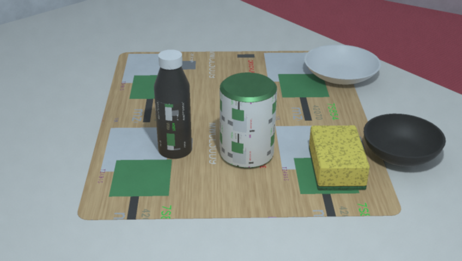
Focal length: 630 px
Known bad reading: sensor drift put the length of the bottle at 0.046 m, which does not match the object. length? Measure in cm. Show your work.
Distance ≈ 83.4 cm
Edges: (169, 49), (176, 158)
Size in pixels = √((176 - 169)² + (158 - 49)²) = 109 px
True size = distance · size in pixels / focal length = 83.4 · 109 / 630 = 14.4 cm
